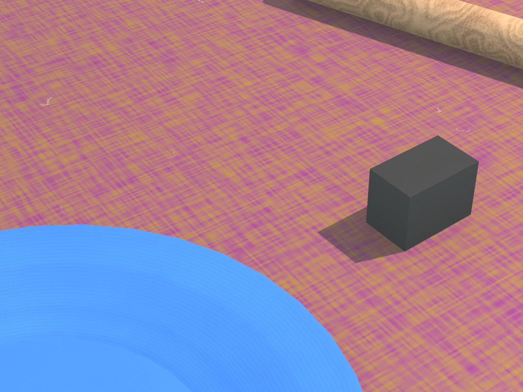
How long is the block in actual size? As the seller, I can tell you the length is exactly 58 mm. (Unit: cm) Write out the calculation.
True span ≈ 5.8 cm (from the question)
Answer: 5.8 cm
